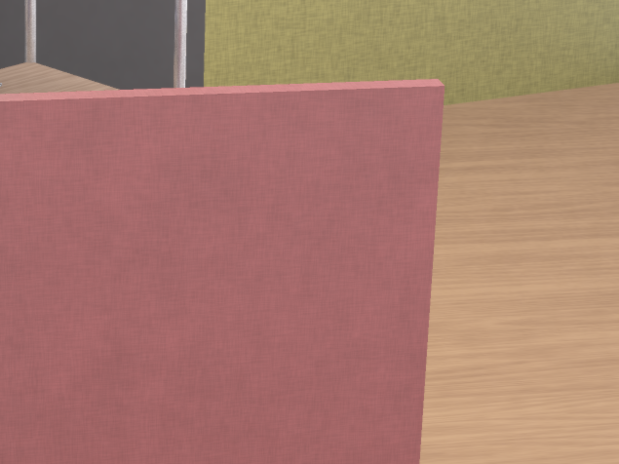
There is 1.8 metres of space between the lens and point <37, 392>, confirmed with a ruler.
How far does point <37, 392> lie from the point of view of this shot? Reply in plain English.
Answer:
According to the information above, 1.8 metres.
